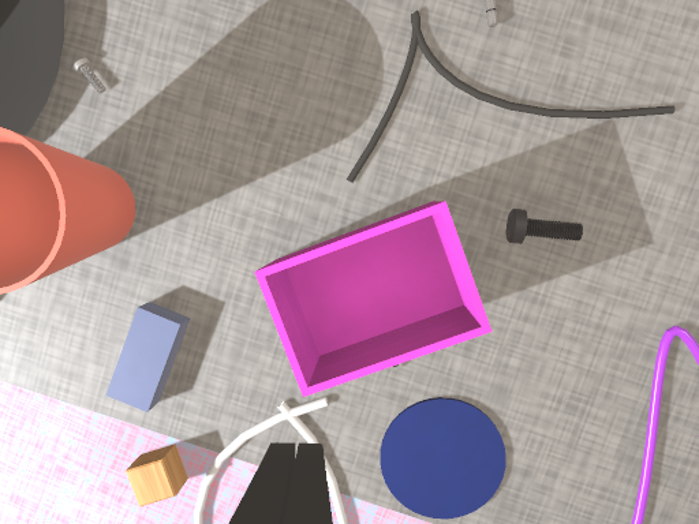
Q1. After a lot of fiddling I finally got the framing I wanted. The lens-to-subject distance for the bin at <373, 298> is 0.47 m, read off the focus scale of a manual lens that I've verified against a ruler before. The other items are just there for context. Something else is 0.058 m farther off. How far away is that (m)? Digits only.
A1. 0.528

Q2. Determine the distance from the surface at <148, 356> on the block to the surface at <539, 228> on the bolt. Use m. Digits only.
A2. 0.321

